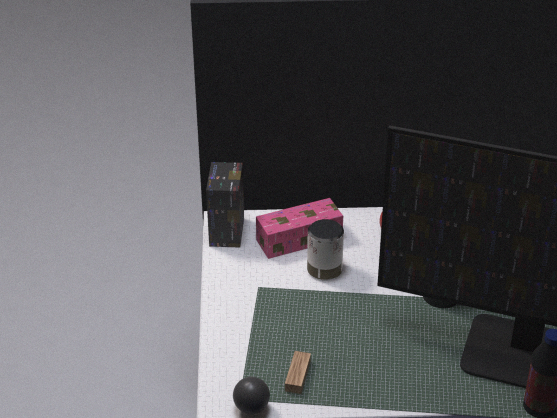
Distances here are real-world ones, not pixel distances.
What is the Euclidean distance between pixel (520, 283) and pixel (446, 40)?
0.62 m
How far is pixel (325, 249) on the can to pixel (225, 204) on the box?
0.24 m
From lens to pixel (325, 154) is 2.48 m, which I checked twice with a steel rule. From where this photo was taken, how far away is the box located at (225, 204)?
2.25 m
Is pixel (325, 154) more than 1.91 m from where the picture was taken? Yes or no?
yes
